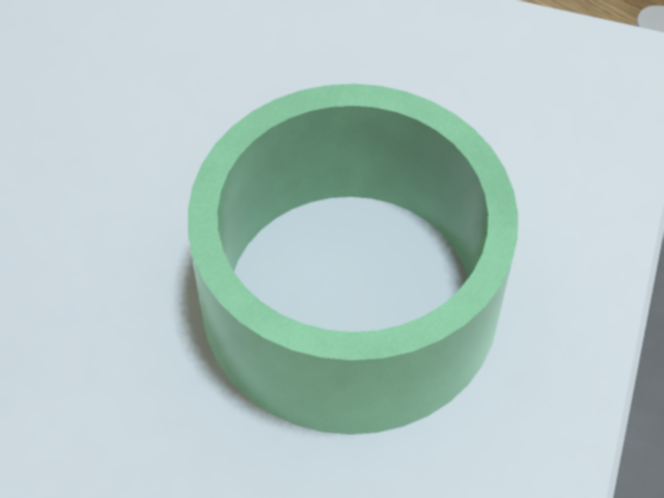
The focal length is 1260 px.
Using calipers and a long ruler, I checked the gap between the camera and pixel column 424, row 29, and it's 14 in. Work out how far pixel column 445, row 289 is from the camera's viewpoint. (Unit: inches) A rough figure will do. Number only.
12
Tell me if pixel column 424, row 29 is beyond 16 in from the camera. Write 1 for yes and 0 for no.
0
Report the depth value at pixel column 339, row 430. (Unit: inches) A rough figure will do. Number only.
11
